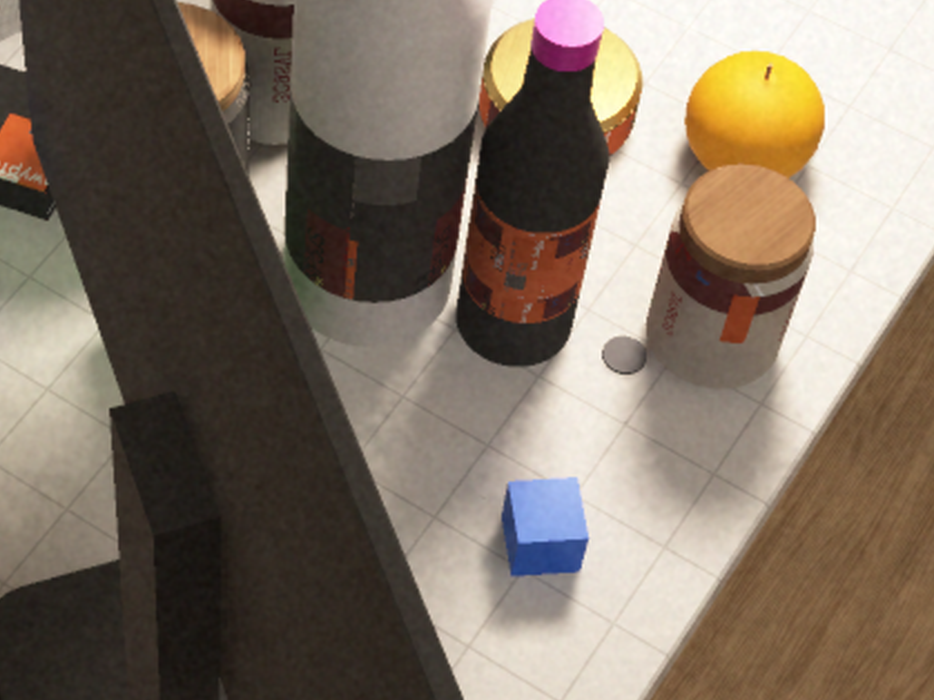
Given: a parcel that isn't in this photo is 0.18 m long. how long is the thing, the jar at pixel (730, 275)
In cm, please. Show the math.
Depth ~ 116.0 cm
Edges: (695, 381), (766, 168)
Span in pixels = sqrt((766 - 695)**2 + (381 - 168)**2) = 225 px
Focal length ~ 2380 px
True span = depth * span in pixels / focal length = 116.0 * 225 / 2380 = 11.0 cm
